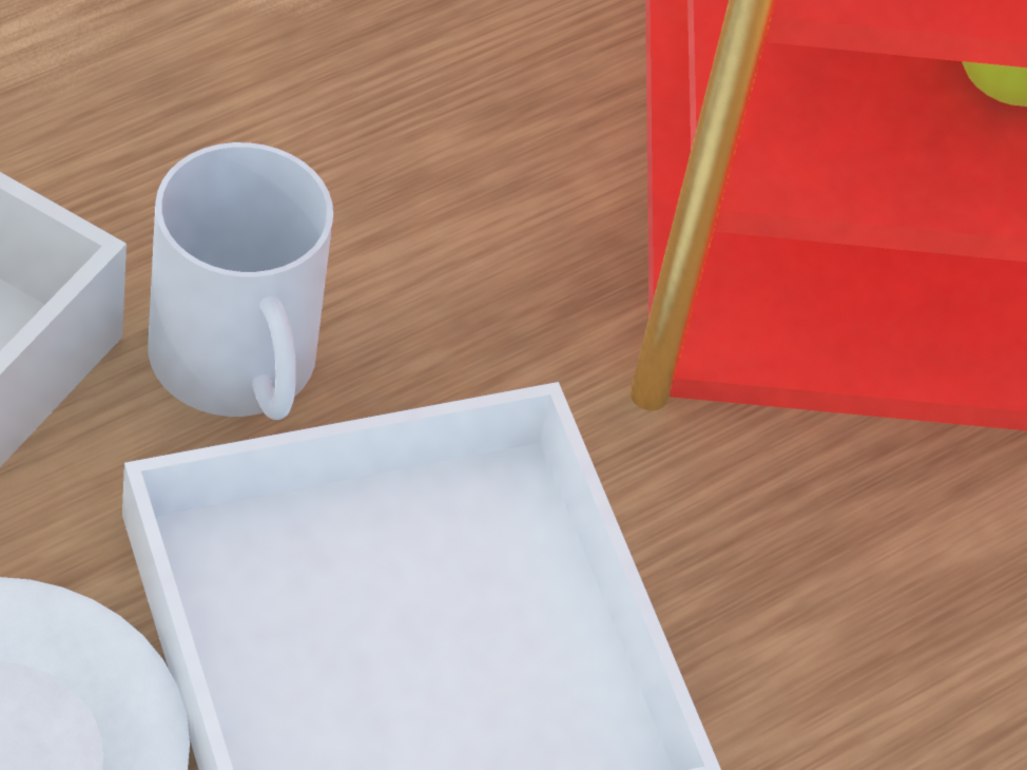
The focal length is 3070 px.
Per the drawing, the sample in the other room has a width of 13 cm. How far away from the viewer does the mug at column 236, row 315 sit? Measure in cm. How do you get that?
Actual span ≈ 8.6 cm
Edge pixels: (152, 269), (324, 290)
Span in the image = √((324 - 152)² + (290 - 269)²) = 173 px
Distance = focal length × actual span / span in the image = 3070 × 8.6 / 173 = 152.6 cm
